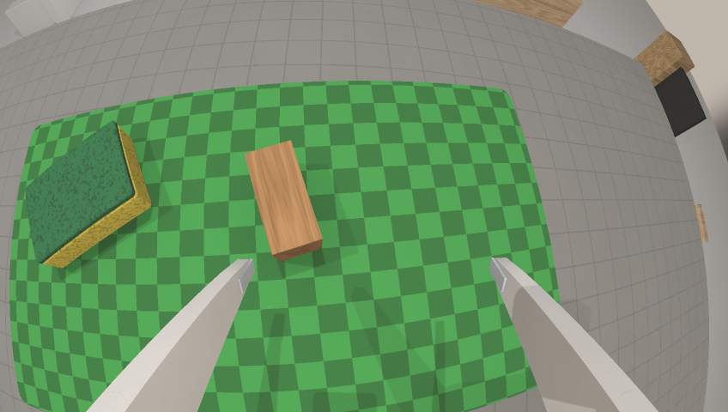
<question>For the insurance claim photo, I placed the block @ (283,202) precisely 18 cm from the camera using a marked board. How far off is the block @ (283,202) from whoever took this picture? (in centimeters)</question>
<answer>18 cm</answer>
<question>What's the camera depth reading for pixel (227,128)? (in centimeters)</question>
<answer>22.6 cm</answer>
